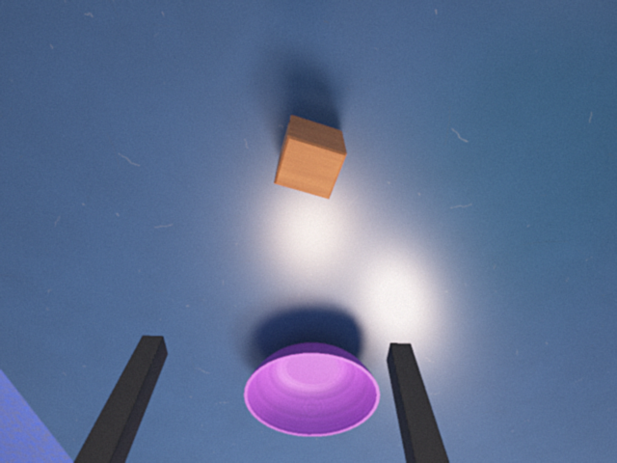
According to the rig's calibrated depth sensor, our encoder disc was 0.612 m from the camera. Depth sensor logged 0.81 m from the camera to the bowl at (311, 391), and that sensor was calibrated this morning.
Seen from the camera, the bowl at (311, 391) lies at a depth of 0.81 m.
